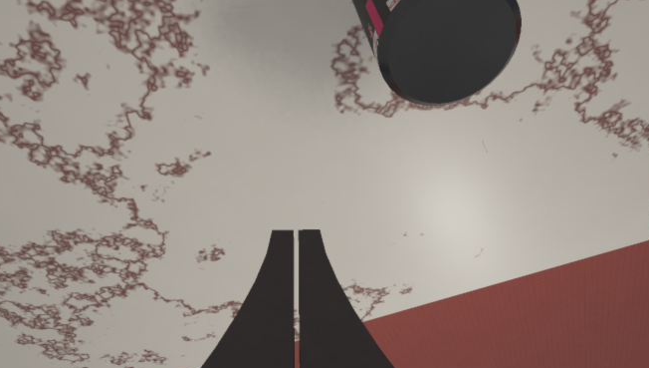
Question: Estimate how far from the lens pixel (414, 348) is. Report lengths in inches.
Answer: 99

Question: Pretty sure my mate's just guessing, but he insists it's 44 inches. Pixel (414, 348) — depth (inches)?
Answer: 99

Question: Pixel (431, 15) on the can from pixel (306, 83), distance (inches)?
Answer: 6.5

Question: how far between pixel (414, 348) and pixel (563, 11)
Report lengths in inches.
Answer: 94.3

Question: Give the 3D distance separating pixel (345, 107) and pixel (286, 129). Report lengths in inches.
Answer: 2

